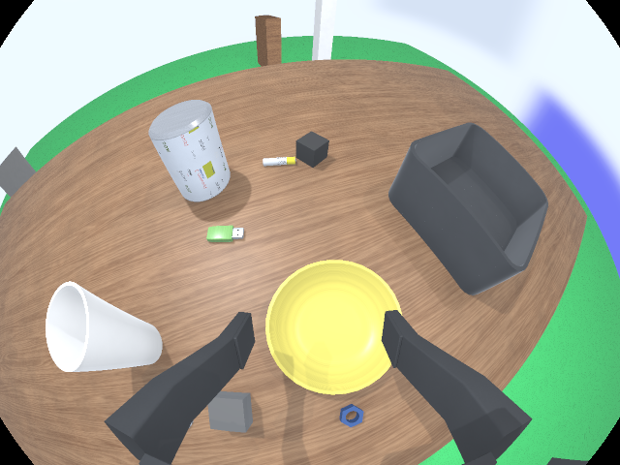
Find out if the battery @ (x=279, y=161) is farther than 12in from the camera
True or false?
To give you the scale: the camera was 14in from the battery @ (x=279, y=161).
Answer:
true
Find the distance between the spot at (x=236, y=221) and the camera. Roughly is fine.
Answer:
12in
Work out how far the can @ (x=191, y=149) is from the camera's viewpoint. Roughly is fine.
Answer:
9in
